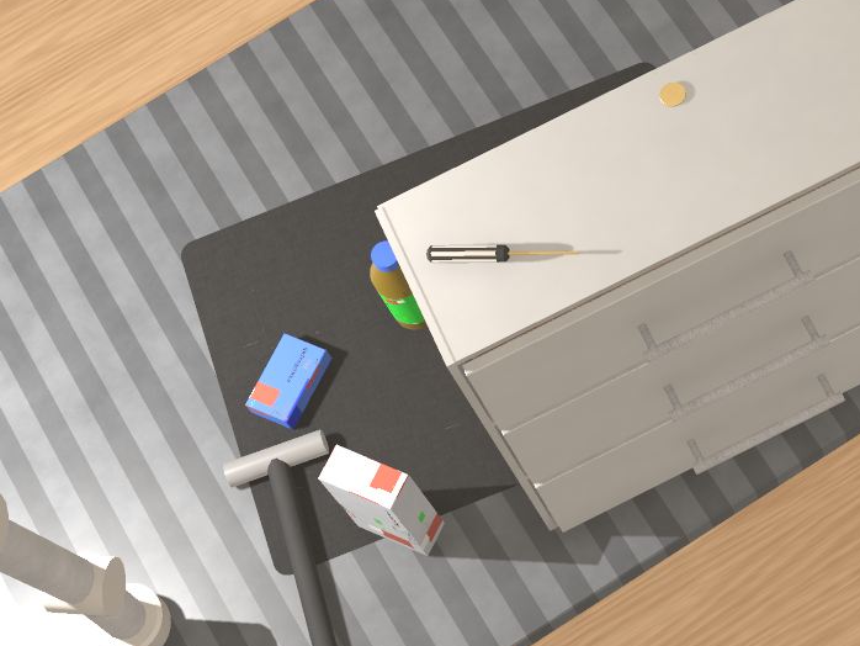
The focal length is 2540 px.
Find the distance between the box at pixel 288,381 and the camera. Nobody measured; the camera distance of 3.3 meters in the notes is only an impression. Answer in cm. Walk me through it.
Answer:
True size ≈ 9.2 cm
Endpoints: (268, 418), (309, 343)
Size in pixels = √((309 − 268)² + (418 − 343)²) = 85 px
Depth = focal length × true size ÷ size in pixels = 2540 × 9.2 ÷ 85 = 274.9 cm
